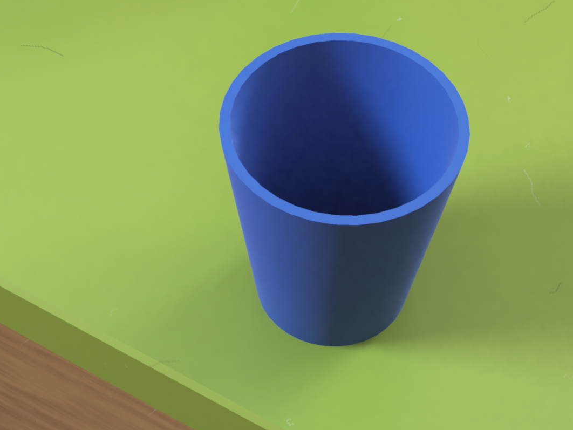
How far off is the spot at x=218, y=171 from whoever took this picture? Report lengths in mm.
471 mm.
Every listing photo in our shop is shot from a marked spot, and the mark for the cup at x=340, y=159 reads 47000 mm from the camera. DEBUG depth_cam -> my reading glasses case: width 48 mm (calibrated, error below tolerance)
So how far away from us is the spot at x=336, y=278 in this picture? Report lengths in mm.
390 mm.
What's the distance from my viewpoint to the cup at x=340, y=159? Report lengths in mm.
That 47000 mm doesn't fit this picture. I'd estimate 435 mm.
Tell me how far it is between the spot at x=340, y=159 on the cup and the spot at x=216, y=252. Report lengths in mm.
52 mm.
